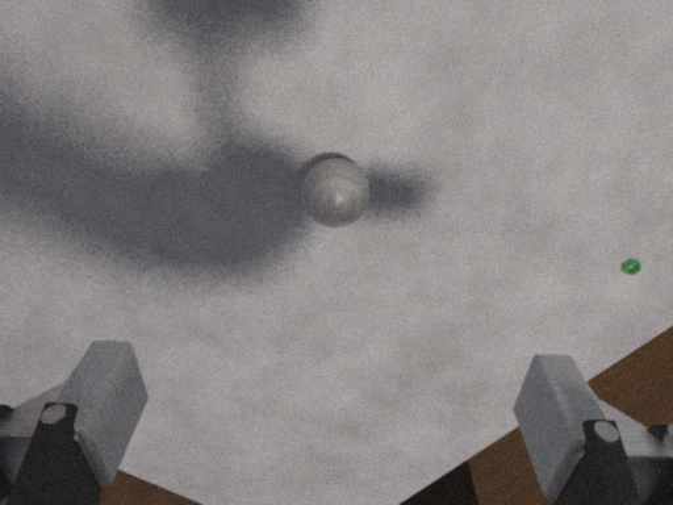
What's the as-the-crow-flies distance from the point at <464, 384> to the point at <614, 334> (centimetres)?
11.8
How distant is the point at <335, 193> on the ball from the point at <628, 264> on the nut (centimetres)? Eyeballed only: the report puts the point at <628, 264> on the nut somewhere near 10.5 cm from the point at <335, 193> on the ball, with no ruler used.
20.9
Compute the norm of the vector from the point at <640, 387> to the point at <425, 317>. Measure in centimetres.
123.4
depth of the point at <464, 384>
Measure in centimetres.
37.6
